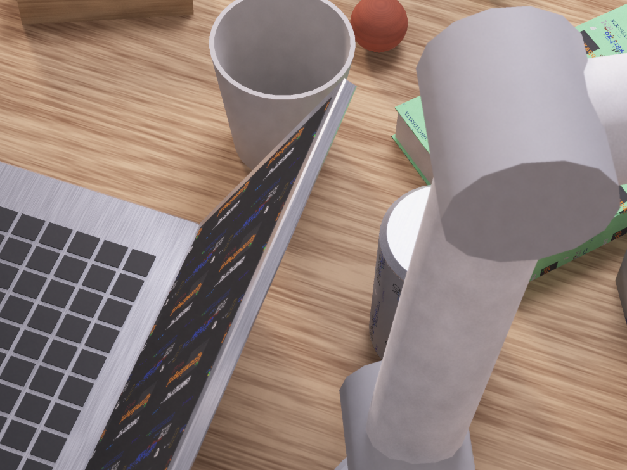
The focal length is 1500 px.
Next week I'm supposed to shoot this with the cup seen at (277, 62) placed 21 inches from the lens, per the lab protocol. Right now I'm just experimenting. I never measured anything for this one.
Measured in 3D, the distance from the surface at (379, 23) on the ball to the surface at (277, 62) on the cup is 3.1 inches.
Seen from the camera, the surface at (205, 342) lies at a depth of 29.1 inches.
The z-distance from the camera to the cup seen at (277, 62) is 38.9 inches.
